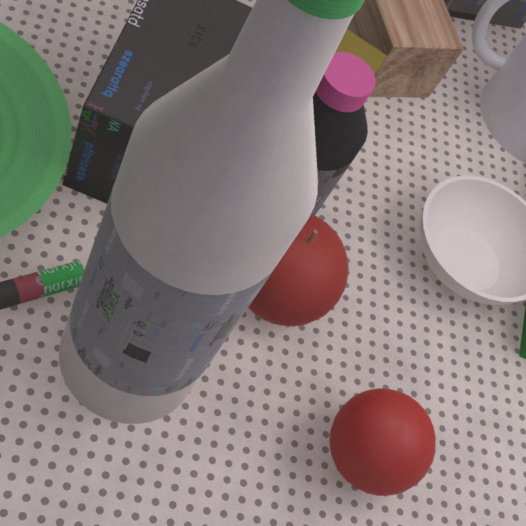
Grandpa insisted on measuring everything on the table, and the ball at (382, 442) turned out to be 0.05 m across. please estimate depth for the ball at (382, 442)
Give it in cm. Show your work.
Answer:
Physical size ≈ 5.0 cm (your figure)
Endpoints: (344, 404), (420, 479)
Apparent size = √((420 − 344)² + (479 − 404)²) = 107 px
Focal length ≈ 950 px
Distance from the camera = focal length × physical size ÷ apparent size = 950 × 5.0 ÷ 107 = 44.4 cm
